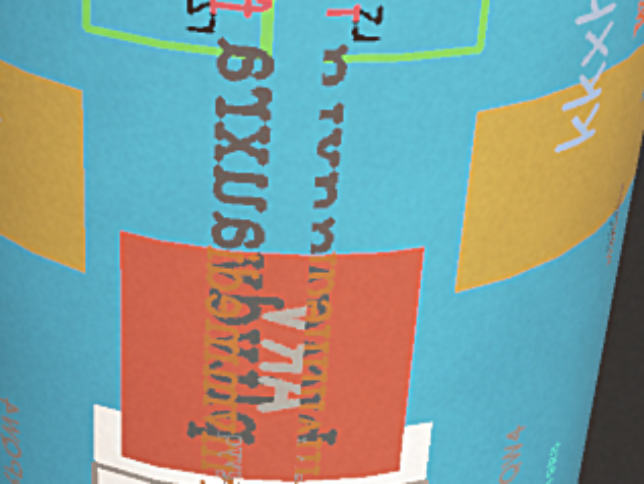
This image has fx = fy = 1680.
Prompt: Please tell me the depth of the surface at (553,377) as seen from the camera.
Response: ~19 centimetres

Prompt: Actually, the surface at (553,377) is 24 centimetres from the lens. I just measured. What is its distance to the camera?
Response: 24 centimetres

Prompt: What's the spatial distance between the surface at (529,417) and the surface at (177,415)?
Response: ~5 centimetres

